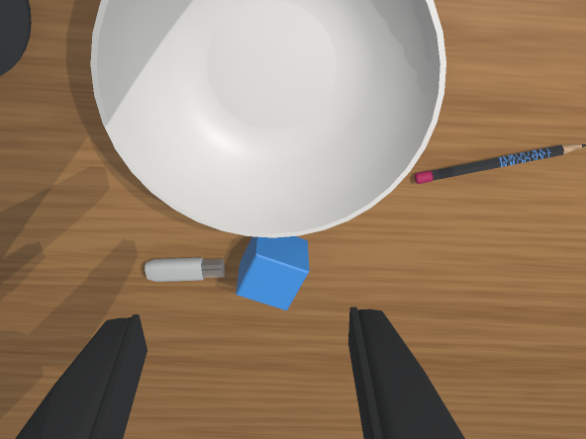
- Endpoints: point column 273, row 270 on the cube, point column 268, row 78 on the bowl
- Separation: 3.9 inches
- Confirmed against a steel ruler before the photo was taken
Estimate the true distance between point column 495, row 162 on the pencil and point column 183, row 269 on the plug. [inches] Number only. 7.2
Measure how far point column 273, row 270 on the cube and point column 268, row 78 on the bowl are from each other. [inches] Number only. 3.9
